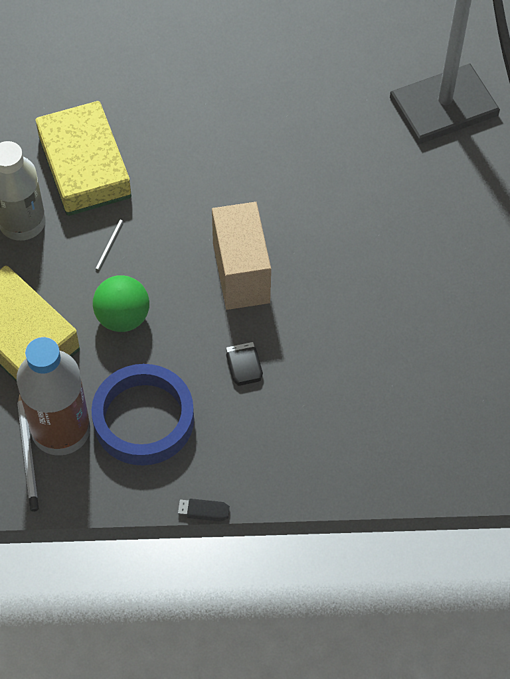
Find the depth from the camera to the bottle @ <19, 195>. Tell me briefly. The depth is 5 ft.
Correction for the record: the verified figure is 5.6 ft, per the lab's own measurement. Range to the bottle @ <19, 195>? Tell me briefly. According to the information above, 5.6 ft.
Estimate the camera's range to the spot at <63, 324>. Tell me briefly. The depth is 5.5 ft.
